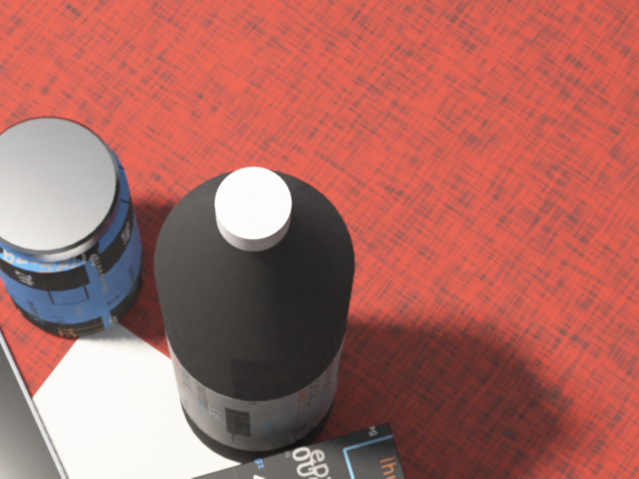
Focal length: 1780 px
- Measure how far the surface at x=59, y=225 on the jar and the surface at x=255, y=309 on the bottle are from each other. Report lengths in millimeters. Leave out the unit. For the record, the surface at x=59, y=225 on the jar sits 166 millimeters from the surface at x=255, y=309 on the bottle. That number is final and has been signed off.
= 166
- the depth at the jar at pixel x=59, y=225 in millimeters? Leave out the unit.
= 869
